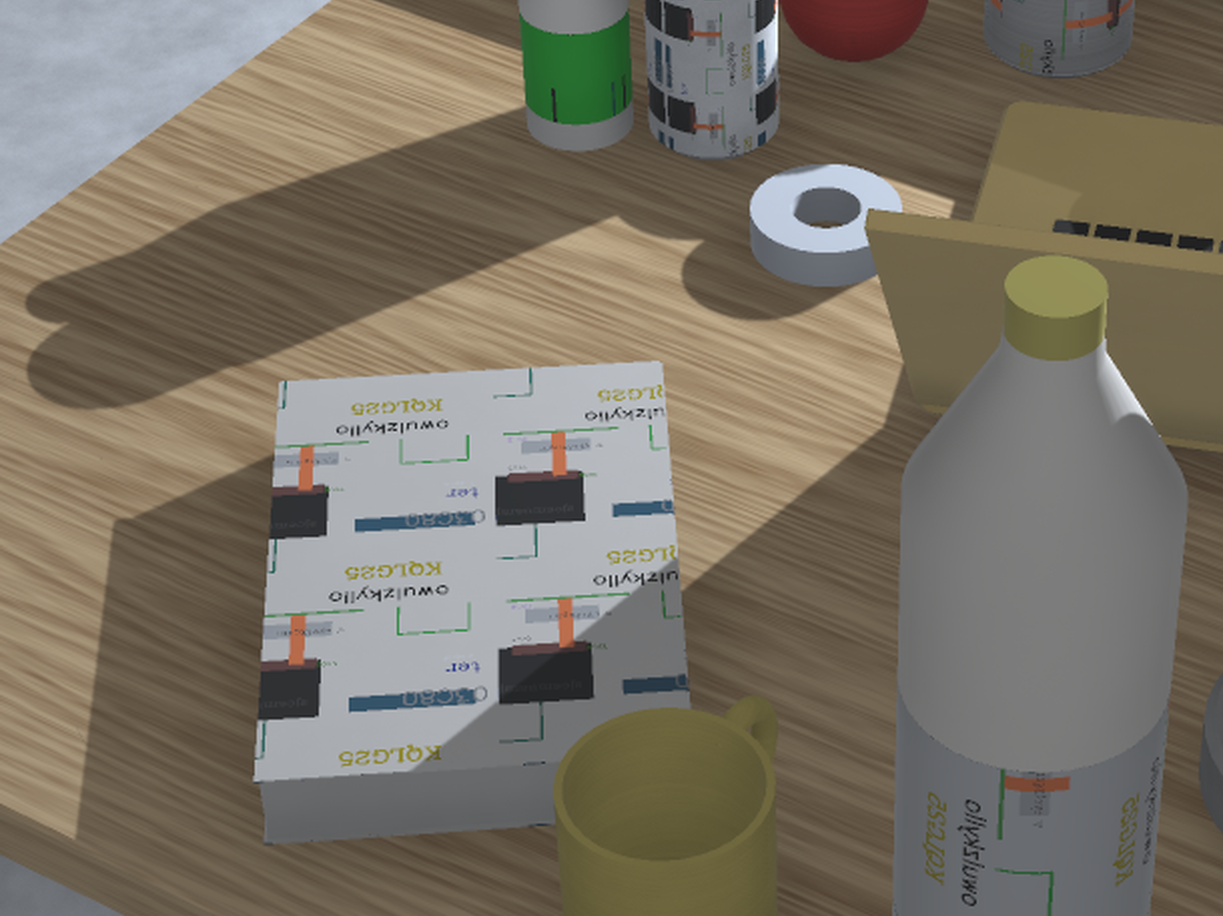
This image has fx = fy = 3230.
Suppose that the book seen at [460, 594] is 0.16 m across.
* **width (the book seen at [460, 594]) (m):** 0.16
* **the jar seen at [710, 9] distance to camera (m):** 1.49
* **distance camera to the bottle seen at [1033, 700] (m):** 1
